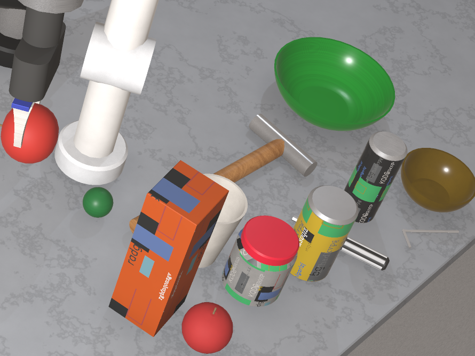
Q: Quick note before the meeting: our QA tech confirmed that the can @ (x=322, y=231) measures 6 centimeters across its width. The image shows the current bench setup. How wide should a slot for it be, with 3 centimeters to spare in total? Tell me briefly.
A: Going by the figure you gave, it's 9 centimeters.
